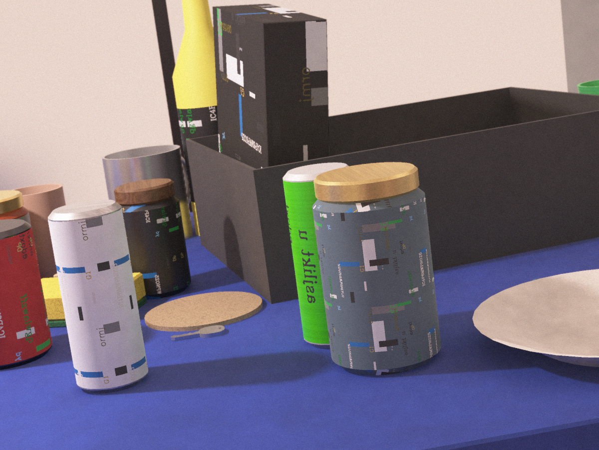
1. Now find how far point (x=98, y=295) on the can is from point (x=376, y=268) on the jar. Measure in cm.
19.9
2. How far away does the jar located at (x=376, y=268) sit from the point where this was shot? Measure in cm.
76.6
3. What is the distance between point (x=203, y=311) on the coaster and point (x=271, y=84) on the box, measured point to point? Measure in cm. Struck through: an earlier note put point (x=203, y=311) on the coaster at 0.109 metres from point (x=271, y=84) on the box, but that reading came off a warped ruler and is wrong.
21.5
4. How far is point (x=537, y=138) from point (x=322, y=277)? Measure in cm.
34.6
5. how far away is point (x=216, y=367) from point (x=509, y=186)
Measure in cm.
35.5
